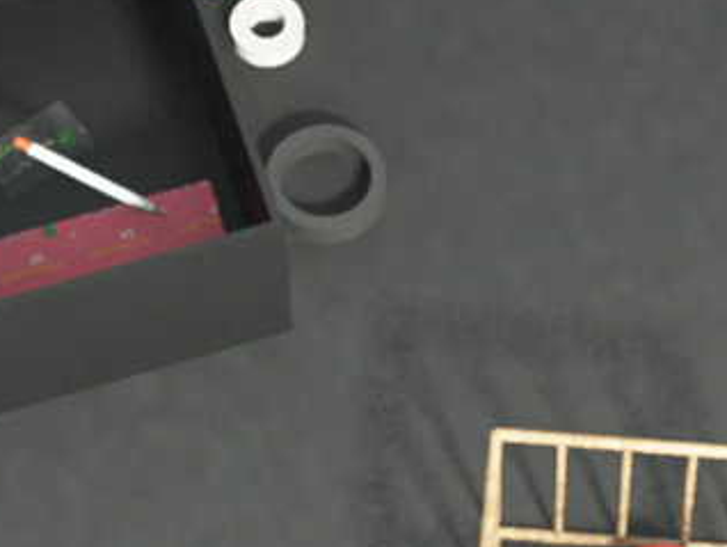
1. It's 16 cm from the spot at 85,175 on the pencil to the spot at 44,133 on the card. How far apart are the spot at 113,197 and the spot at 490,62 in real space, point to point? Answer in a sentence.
I get 30 cm.
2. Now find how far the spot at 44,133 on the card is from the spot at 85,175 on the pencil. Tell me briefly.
Based on your figure, 16 cm.
